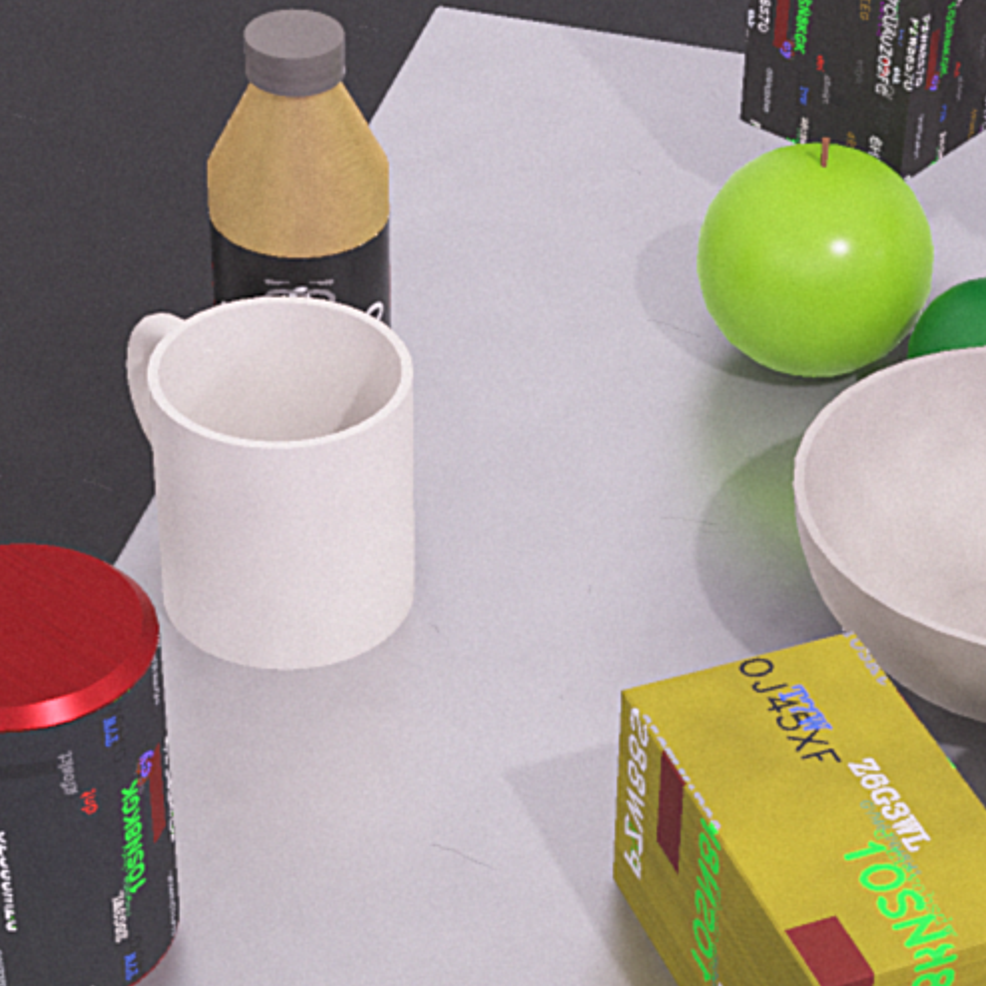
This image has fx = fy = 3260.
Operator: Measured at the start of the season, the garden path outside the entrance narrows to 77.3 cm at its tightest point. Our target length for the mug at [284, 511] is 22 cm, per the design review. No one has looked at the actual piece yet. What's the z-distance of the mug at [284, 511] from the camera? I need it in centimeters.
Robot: 95.8
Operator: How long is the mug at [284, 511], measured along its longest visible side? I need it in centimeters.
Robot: 11.4
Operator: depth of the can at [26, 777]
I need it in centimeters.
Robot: 82.1
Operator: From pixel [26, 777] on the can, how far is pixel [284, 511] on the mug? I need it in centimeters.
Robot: 16.2
